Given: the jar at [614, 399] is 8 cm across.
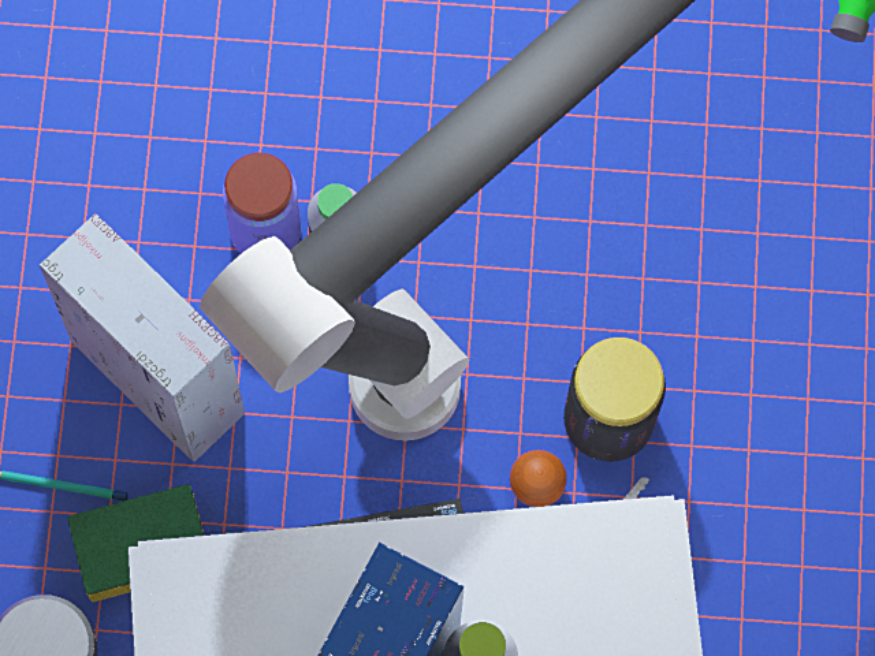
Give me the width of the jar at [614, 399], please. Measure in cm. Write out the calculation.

Actual size = 8.0 cm, as given
Answer: 8.0 cm
